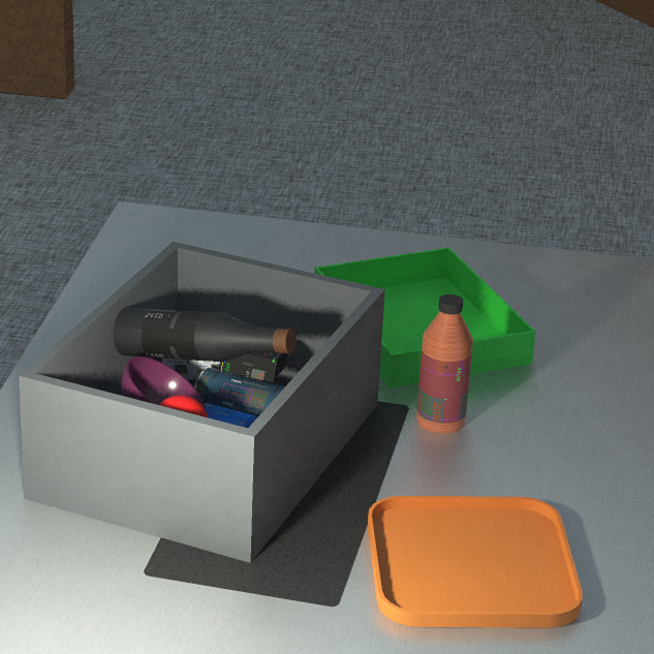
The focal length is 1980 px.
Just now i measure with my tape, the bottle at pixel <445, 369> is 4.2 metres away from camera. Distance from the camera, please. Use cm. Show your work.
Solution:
Distance ≈ 420.0 cm (from the question)
So the depth is 420.0 cm.
